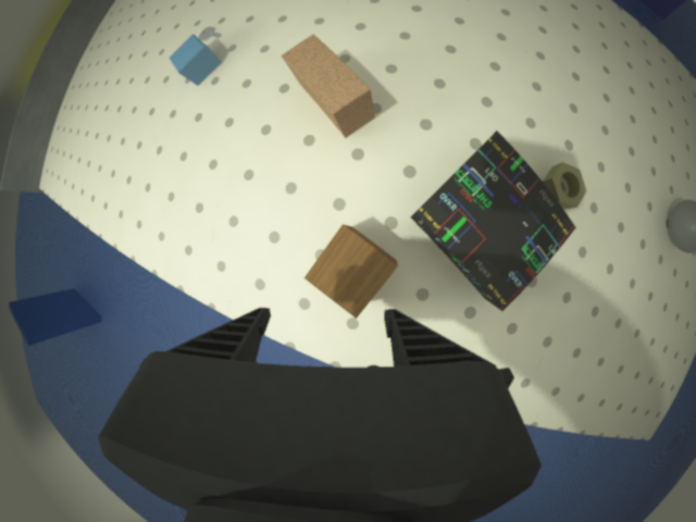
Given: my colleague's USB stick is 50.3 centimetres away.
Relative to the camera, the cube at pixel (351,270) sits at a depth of 20.3 centimetres.
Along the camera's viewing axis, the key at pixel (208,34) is 25.2 centimetres out.
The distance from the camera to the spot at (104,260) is 133.6 centimetres.
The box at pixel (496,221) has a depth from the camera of 18.4 centimetres.
